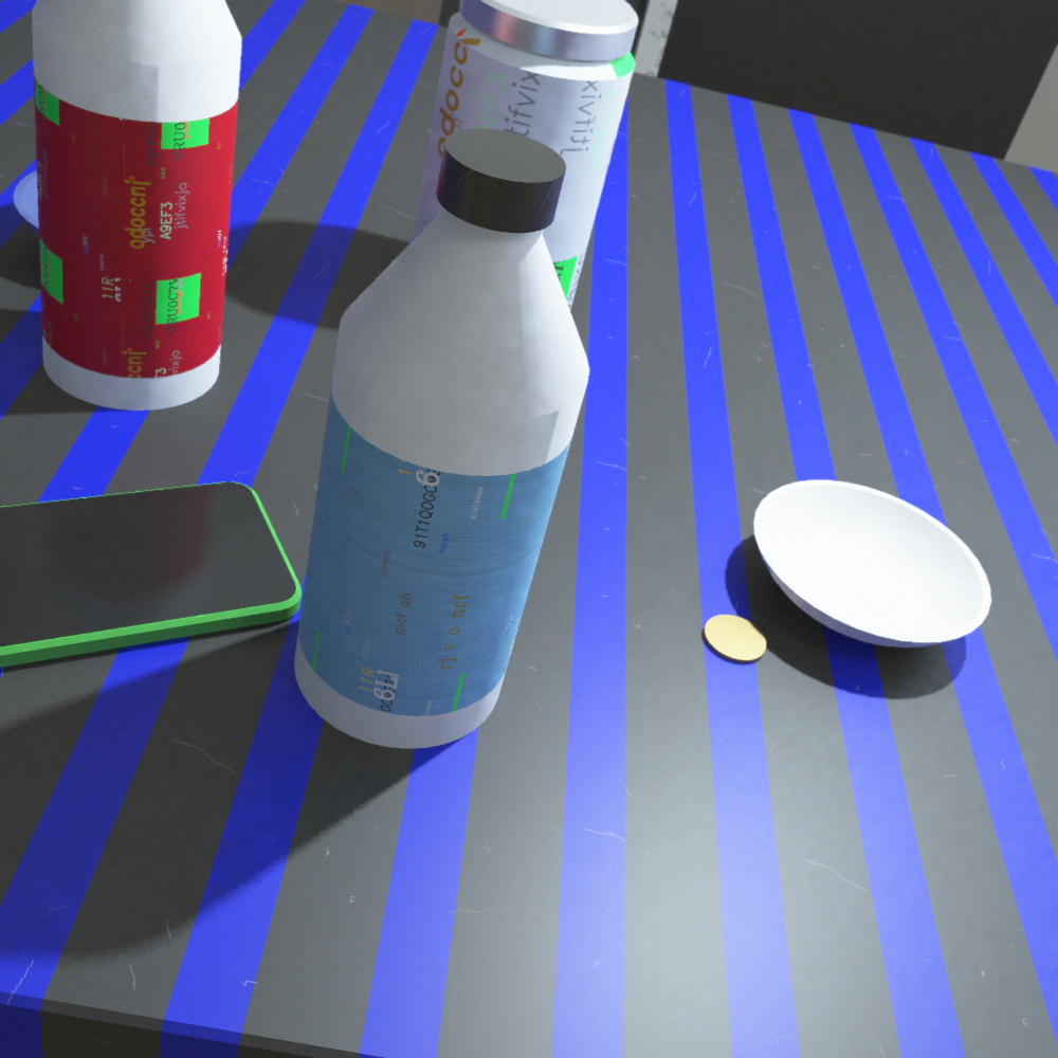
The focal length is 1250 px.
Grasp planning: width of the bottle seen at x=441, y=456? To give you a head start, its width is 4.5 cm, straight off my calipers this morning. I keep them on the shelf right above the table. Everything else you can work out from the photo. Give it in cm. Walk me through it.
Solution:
True span ~ 4.5 cm (as stated)
No estimate is needed, so the answer is 4.5 cm.
